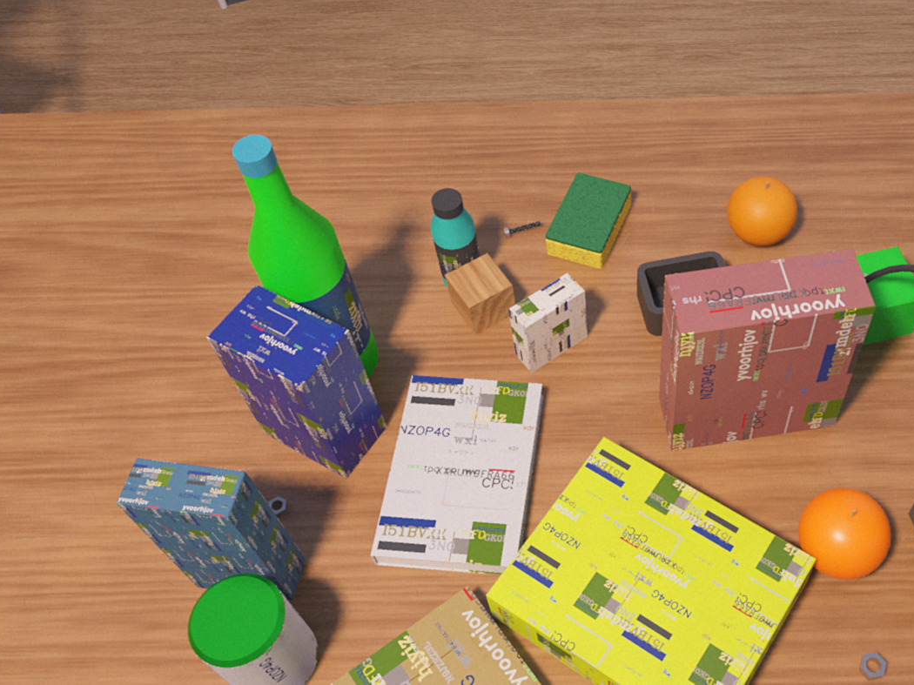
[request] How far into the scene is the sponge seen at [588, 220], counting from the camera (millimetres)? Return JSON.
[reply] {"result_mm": 1097}
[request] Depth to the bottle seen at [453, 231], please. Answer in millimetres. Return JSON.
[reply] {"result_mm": 1009}
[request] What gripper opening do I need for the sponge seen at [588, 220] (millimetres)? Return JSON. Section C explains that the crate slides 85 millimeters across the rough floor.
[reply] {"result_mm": 70}
